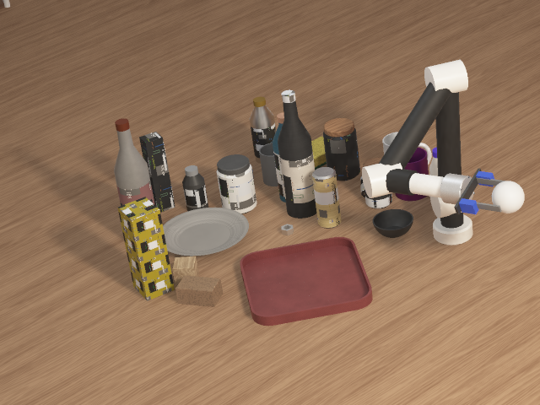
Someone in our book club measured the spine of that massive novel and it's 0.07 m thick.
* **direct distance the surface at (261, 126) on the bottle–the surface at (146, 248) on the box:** 0.6 m
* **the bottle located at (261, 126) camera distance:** 3.56 m
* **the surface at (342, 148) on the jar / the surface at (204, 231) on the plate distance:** 0.38 m
